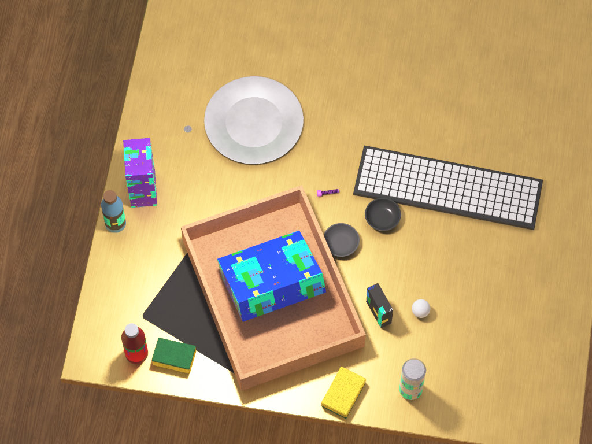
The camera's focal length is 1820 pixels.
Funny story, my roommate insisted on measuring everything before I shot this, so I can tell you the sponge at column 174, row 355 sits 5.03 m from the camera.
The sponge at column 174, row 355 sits 5.03 m from the camera.
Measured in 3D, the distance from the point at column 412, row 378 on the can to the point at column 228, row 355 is 0.54 m.
